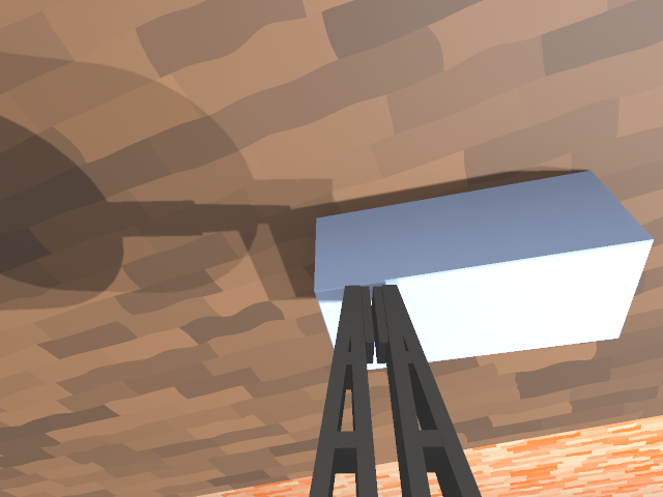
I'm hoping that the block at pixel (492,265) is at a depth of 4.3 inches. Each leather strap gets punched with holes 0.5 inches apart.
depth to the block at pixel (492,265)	4.6 inches
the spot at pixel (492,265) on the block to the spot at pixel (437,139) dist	1.7 inches
